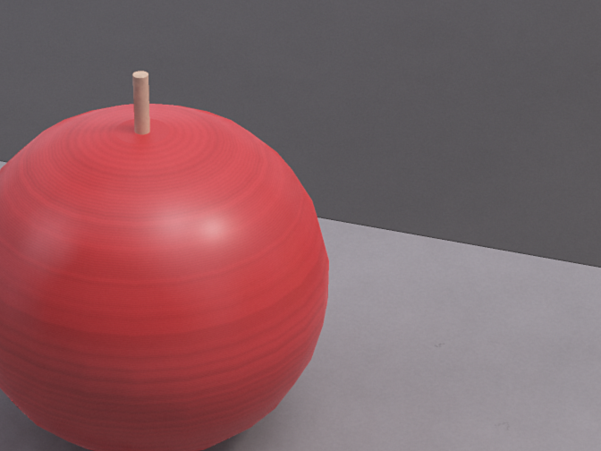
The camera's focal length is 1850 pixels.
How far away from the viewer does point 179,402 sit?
290 millimetres
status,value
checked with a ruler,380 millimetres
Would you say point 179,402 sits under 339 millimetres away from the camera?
nope
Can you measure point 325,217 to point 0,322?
144 millimetres
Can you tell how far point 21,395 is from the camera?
391 millimetres
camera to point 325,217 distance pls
507 millimetres
